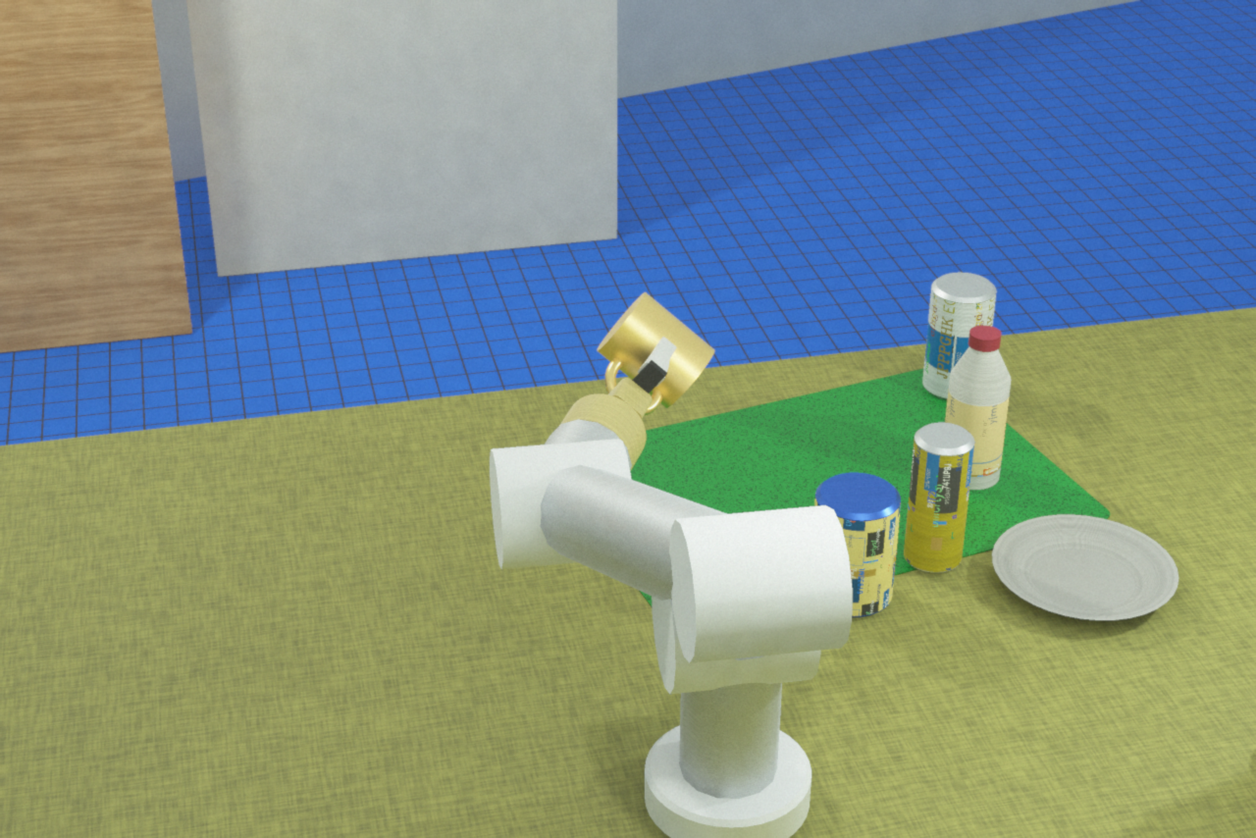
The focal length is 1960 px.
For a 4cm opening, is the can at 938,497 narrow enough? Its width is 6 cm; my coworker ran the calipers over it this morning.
no

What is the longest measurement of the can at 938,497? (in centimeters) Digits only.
16

